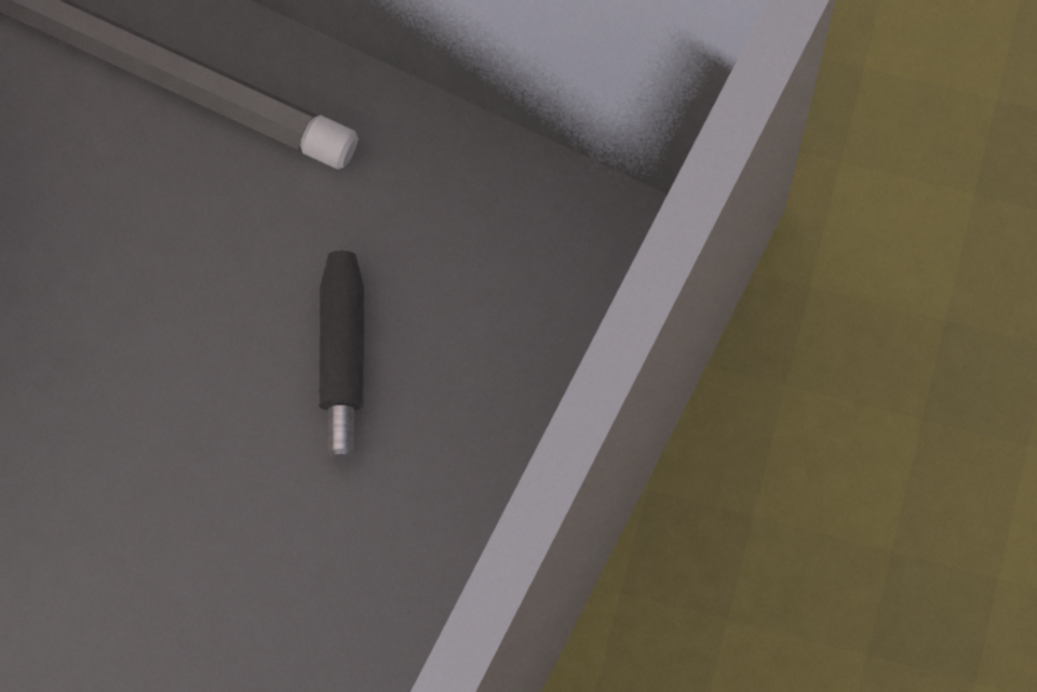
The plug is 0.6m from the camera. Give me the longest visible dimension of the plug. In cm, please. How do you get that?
Depth ≈ 60.0 cm (as stated)
Edge pixels: (341, 251), (341, 457)
Span in the image = 457 − 251 = 206 px
Focal length ≈ 3310 px
Real span = depth × span in the image ÷ focal length = 60.0 × 206 ÷ 3310 = 3.7 cm
